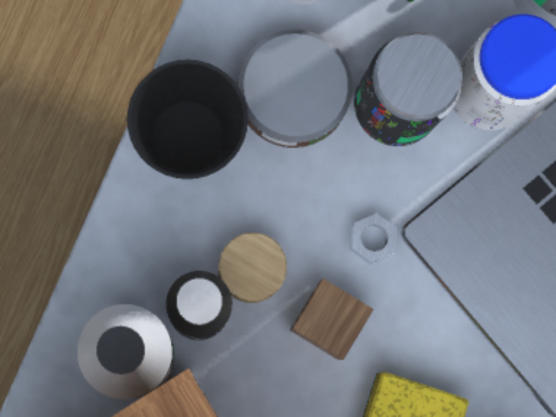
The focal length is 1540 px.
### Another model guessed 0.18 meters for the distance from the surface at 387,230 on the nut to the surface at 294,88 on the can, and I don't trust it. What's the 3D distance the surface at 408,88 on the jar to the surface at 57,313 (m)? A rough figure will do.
0.31

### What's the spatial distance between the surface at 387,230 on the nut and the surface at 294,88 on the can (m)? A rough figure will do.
0.13

